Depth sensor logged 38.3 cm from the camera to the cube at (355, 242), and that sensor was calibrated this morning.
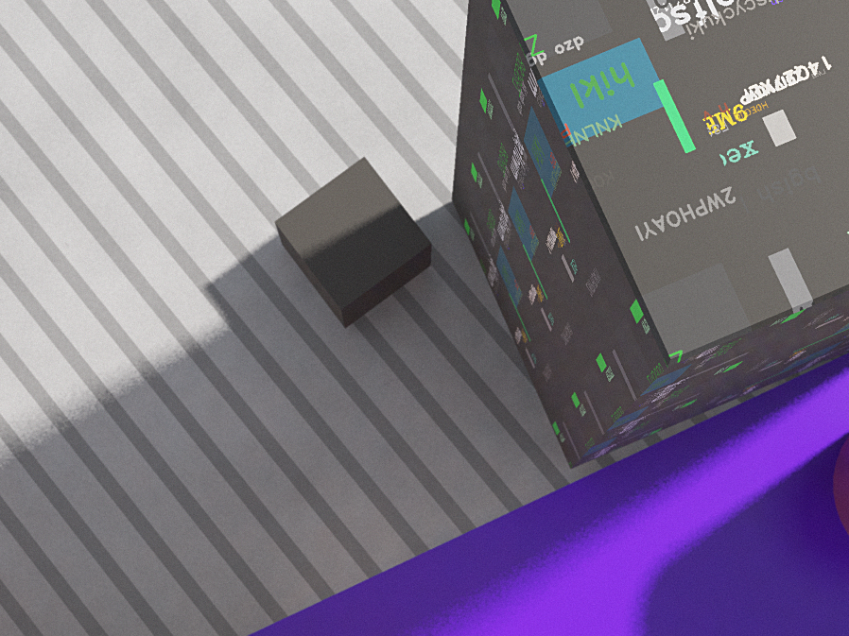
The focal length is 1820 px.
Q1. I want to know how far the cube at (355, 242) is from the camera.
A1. 38.3 cm.

